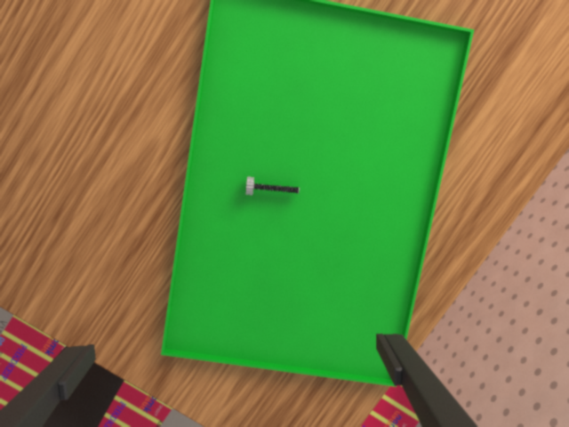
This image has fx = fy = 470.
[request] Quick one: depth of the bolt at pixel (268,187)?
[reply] around 37.3cm
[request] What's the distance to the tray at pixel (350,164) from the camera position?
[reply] around 38.2cm
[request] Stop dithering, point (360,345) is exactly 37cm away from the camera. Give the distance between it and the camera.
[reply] 37cm
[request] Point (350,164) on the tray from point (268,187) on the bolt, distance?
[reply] around 6.3cm
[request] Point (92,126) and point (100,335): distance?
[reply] around 15.7cm
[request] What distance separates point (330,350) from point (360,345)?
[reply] around 2.4cm
